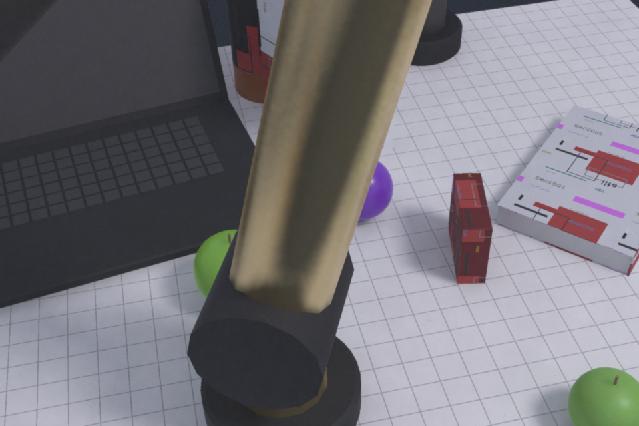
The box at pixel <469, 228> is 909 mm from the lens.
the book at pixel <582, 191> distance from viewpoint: 1029 mm
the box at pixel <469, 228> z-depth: 909 mm
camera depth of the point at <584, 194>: 1025 mm
